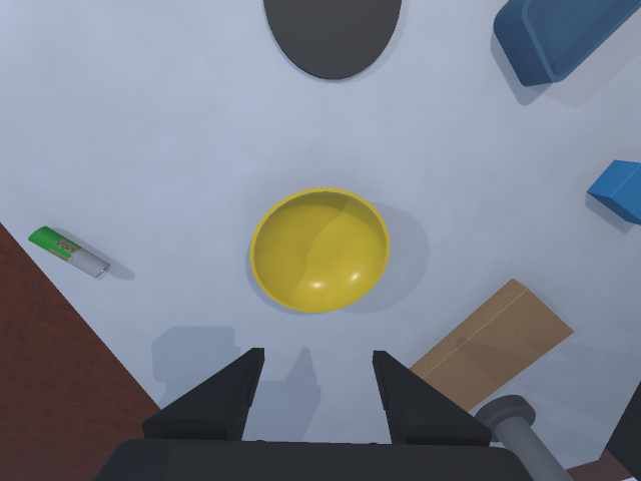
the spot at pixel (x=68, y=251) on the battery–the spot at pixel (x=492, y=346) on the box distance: 16.9 in
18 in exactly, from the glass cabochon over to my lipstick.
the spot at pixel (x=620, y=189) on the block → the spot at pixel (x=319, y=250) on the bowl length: 11.1 in
